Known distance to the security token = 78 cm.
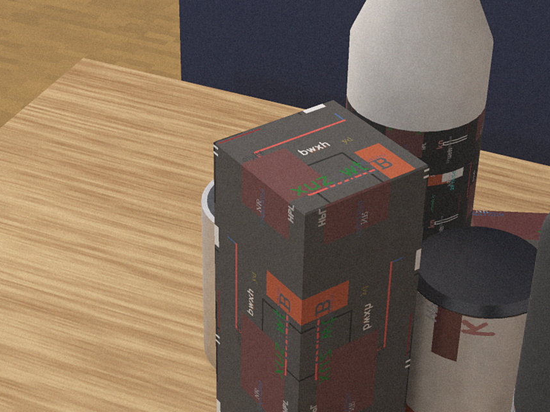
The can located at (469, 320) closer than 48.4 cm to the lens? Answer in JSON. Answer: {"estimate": false}
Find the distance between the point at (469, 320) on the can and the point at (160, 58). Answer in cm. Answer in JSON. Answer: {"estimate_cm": 217.5}
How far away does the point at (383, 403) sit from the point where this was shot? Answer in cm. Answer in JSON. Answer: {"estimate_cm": 66.2}
